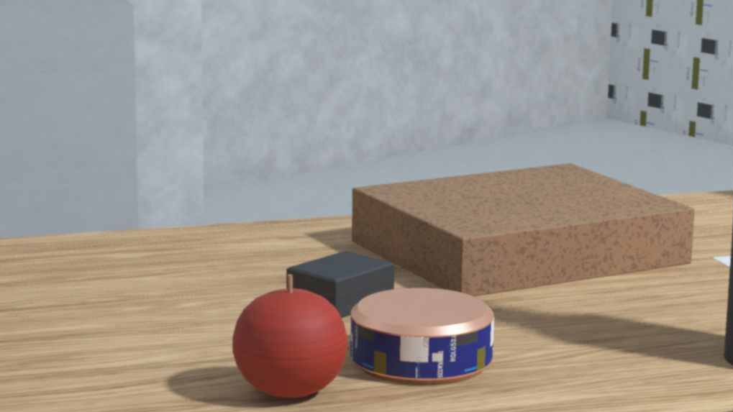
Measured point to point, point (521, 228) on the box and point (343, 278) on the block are 14.1 cm apart.
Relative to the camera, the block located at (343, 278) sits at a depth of 117.2 cm.
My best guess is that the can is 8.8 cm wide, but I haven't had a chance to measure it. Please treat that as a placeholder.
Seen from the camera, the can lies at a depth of 105.1 cm.
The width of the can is 8.3 cm.
